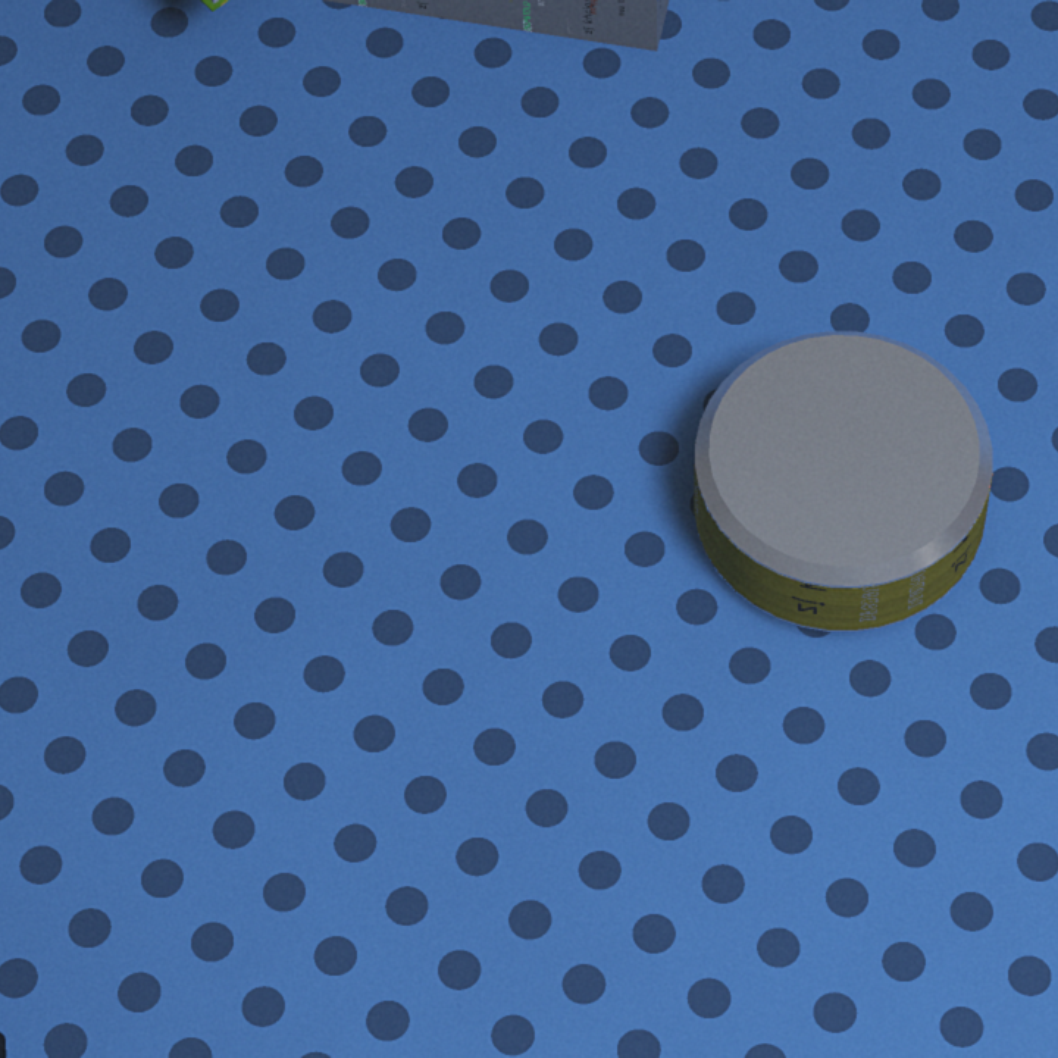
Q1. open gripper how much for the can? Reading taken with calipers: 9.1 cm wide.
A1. The width across the can works out to 9.1 cm.

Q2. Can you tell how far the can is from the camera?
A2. The depth of the can is 121.2 cm.

